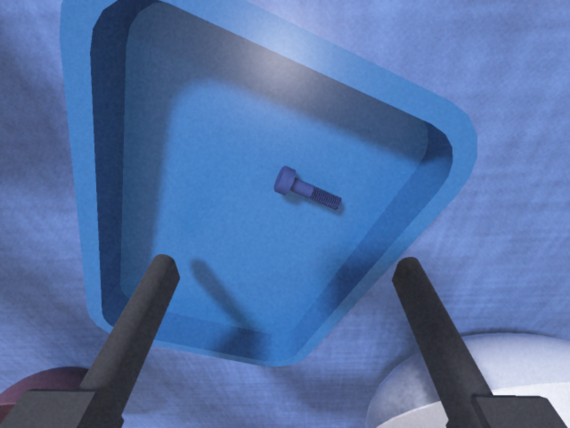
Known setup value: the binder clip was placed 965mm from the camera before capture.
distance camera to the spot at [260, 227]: 129mm.
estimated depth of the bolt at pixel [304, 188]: 106mm.
